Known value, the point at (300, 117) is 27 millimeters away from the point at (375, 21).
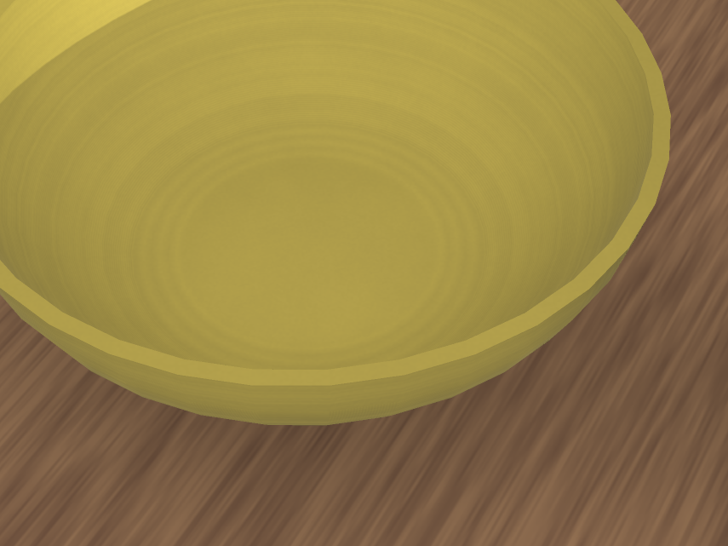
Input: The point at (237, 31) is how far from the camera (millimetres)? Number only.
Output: 303
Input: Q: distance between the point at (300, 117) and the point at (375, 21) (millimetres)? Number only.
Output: 27
